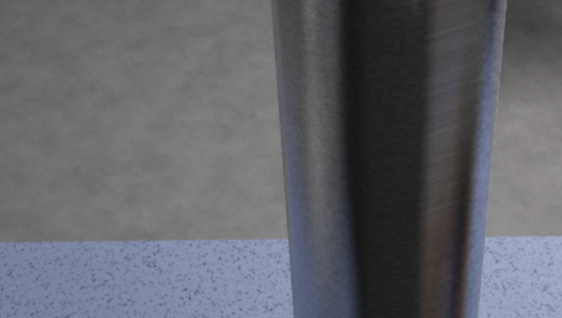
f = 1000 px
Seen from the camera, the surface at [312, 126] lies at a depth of 284 millimeters.
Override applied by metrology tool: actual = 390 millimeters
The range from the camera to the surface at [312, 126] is 390 millimeters.
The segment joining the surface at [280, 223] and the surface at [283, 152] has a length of 2204 millimeters.
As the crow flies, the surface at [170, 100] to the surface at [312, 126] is 2624 millimeters.
